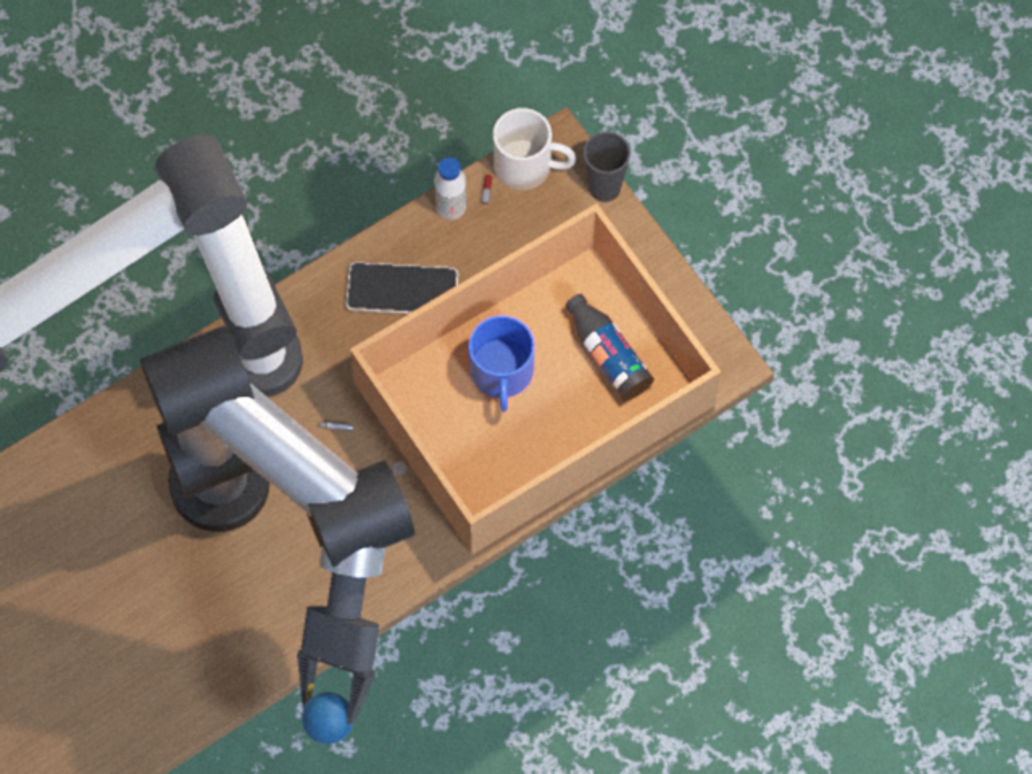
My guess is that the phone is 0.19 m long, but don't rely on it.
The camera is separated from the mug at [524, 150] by 4.4 m.
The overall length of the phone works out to 0.14 m.
